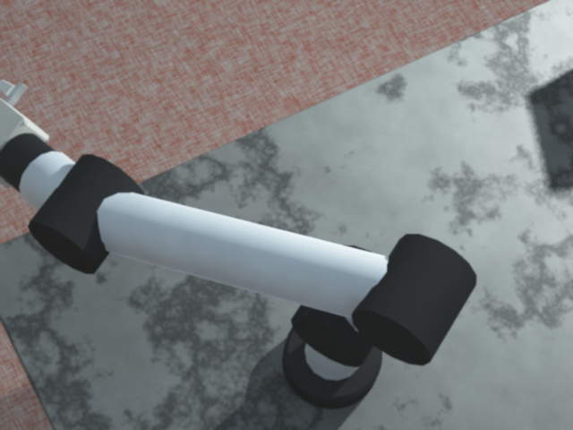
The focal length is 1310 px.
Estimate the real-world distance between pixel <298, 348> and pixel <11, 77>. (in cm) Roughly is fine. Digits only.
136
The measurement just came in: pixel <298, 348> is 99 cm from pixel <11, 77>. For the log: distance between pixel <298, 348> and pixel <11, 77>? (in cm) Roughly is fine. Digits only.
99
